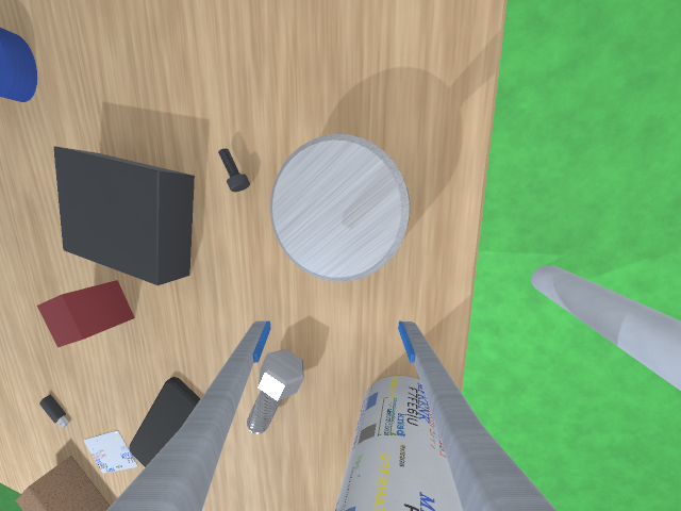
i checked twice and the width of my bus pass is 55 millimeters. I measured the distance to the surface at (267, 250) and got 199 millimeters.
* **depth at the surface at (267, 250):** 199 millimeters.
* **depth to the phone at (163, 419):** 268 millimeters.
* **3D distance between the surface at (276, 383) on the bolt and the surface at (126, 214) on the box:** 173 millimeters.
